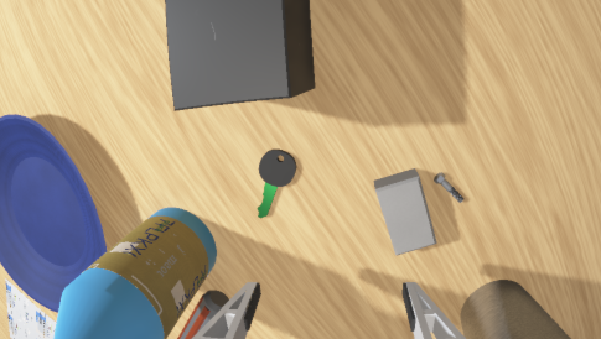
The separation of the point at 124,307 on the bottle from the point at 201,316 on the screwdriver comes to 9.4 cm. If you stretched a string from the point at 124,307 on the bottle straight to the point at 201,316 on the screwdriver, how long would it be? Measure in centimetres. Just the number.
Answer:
9.4
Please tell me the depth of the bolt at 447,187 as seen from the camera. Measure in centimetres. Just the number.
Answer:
19.1
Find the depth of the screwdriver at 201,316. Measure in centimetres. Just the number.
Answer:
22.2
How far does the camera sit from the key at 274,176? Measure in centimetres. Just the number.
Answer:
20.6
